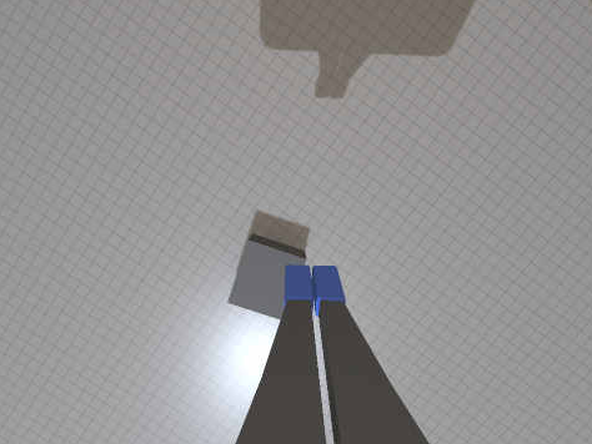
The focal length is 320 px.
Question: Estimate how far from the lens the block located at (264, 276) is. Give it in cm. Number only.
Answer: 22.7

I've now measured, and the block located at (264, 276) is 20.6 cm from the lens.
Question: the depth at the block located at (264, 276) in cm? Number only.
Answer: 20.6

